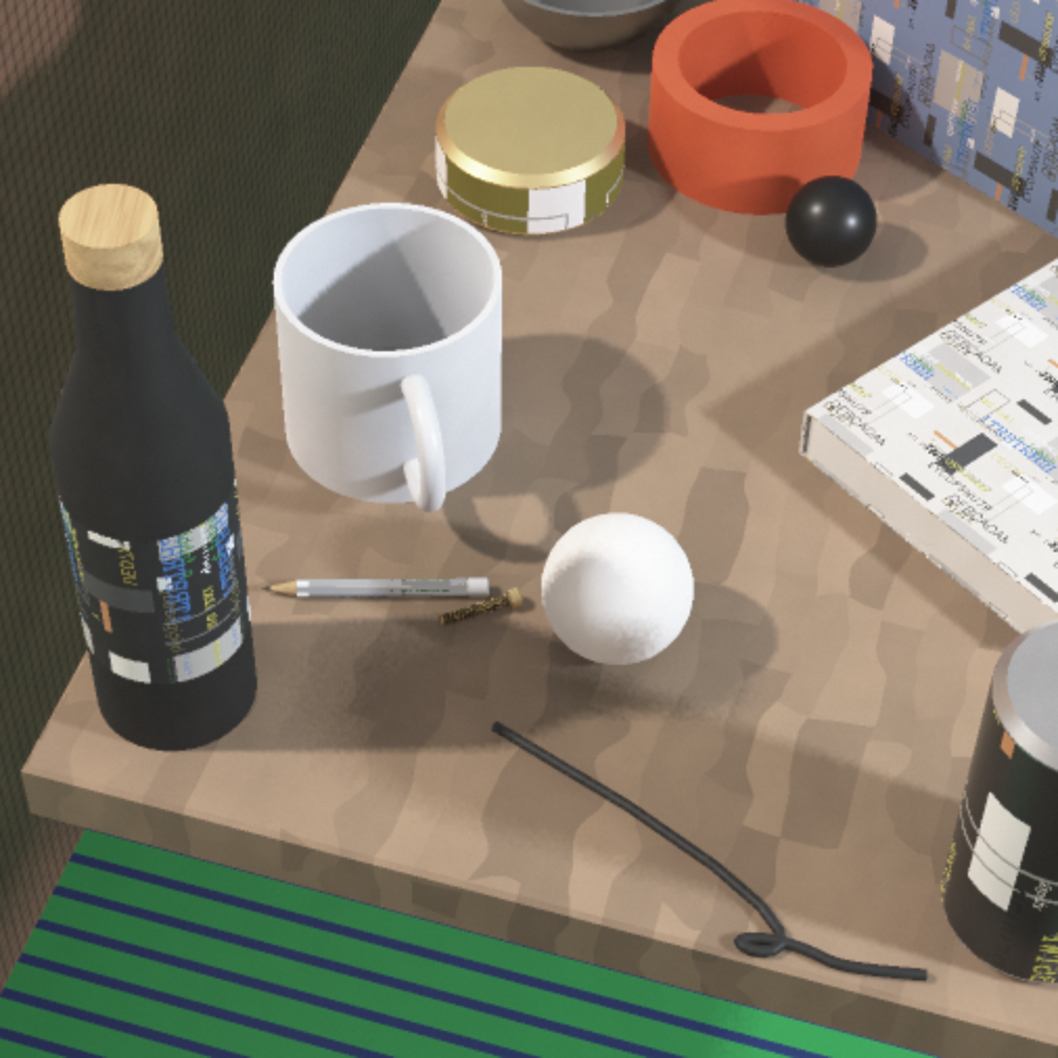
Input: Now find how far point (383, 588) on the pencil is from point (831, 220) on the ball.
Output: About 26.5 centimetres.
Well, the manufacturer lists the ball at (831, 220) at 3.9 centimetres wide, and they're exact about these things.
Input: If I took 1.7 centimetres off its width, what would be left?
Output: 2.2 centimetres.
